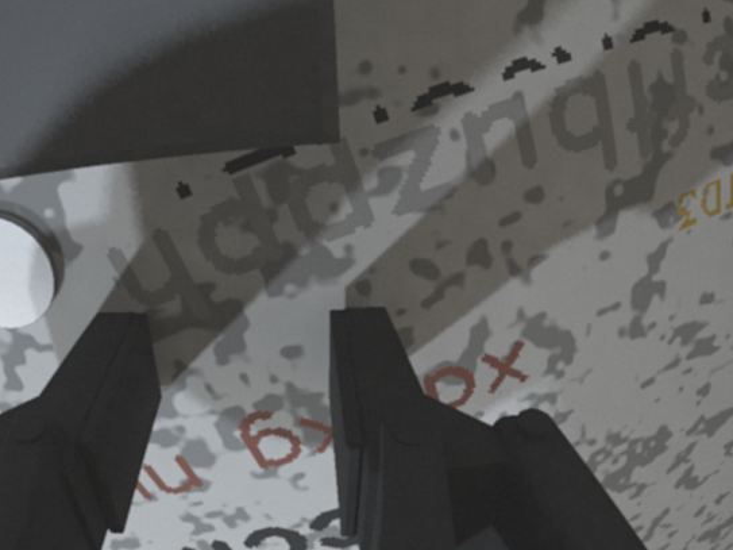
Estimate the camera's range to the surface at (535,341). I'd say 4.2 in.
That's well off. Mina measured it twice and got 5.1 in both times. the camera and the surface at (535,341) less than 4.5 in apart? No.
